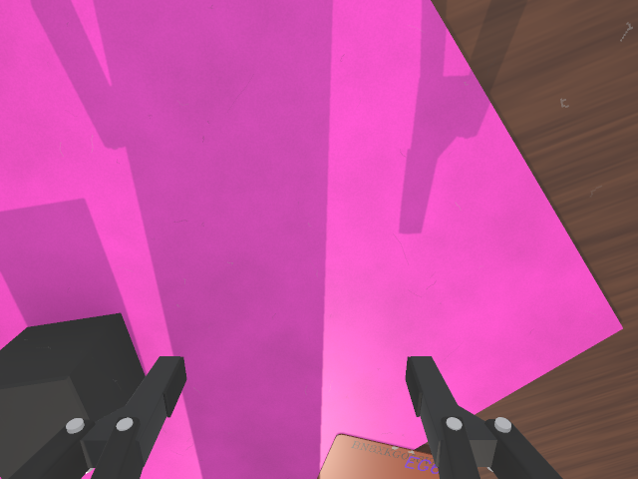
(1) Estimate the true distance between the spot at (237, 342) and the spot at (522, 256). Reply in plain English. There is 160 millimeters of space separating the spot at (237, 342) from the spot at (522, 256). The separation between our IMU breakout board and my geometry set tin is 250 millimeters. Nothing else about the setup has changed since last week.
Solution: Between the spot at (237, 342) and the spot at (522, 256), the distance is 160 millimeters.
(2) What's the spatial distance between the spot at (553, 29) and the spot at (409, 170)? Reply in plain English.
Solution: A straight line from the spot at (553, 29) to the spot at (409, 170) would be 85 millimeters long.
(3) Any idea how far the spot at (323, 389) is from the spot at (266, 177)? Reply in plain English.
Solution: The straight-line distance between the spot at (323, 389) and the spot at (266, 177) is 130 millimeters.
